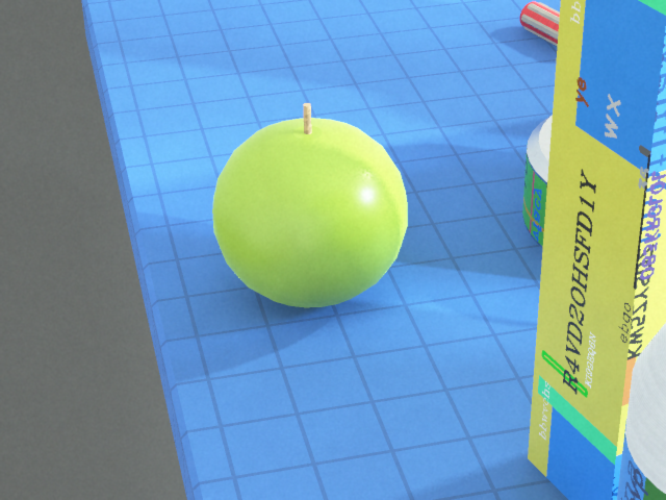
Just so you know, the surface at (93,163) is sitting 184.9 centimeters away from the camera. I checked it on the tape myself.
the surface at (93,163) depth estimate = 184.9 centimeters.
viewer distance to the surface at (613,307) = 29.6 centimeters.
